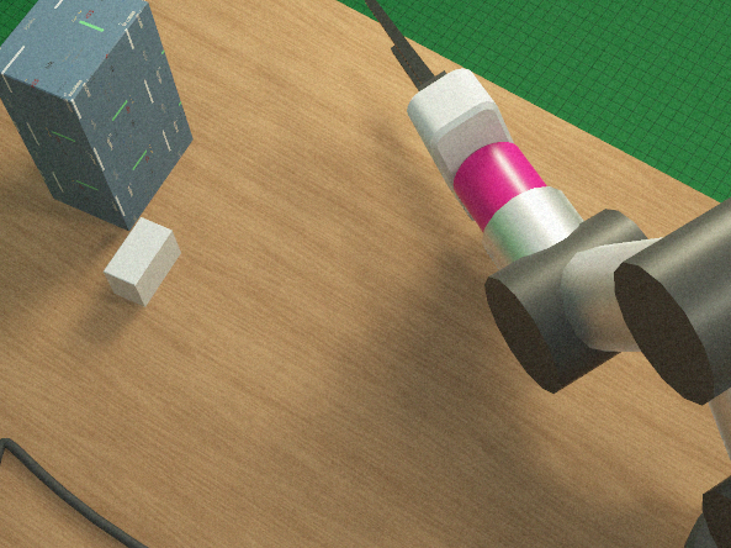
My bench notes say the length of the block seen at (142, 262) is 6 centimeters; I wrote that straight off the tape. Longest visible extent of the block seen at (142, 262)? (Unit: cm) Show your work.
True size ~ 6.0 cm (as stated)
No estimate is needed, so the answer is 6.0 cm.
